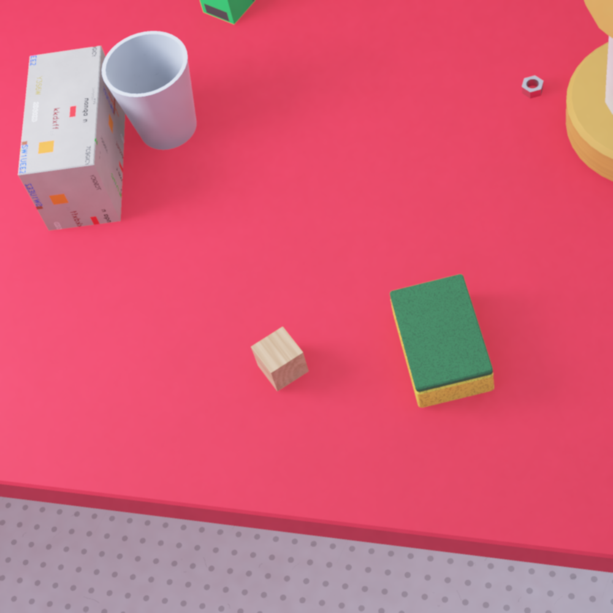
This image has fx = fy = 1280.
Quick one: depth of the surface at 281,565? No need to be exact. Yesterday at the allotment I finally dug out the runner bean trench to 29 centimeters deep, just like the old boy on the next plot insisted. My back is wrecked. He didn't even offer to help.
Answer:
Maybe 164 centimeters.
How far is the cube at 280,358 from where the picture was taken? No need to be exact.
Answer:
I'd estimate 94 centimeters.
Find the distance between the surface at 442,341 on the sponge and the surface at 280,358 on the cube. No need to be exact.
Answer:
approx 12 centimeters
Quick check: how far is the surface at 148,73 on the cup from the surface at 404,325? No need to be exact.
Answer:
34 centimeters
